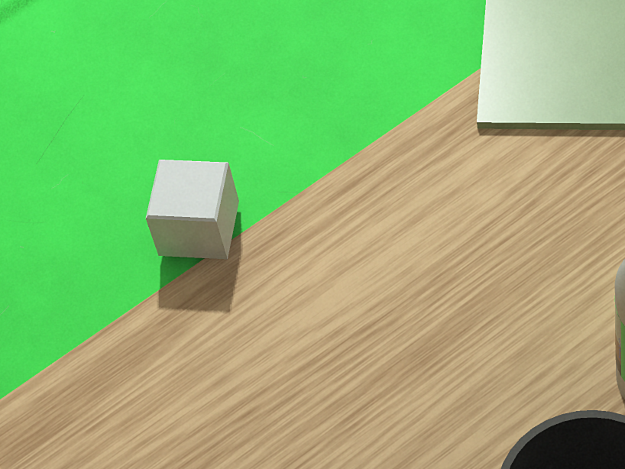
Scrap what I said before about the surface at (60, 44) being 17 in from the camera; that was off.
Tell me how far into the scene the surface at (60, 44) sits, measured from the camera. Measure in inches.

38.9 in.

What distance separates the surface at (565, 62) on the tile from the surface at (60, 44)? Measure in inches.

9.6 in.

